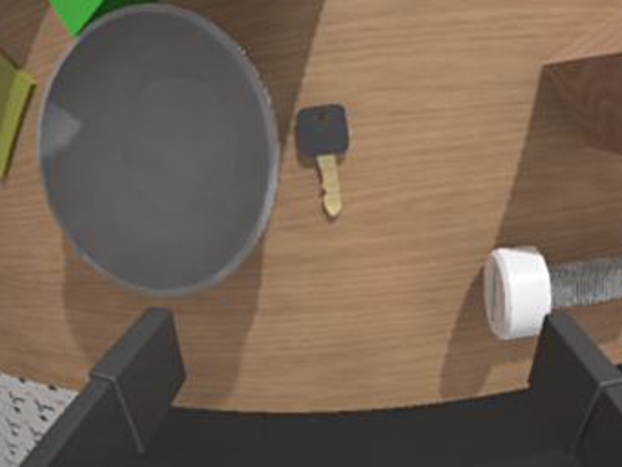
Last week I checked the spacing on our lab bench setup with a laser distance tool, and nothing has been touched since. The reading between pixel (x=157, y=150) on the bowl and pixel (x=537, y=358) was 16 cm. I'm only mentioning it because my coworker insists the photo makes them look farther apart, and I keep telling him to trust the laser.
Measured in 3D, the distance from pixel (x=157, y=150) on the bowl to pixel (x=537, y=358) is 16 cm.
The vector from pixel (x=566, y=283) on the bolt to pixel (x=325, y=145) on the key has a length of 11 cm.
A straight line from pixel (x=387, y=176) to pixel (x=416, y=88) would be 4 cm long.
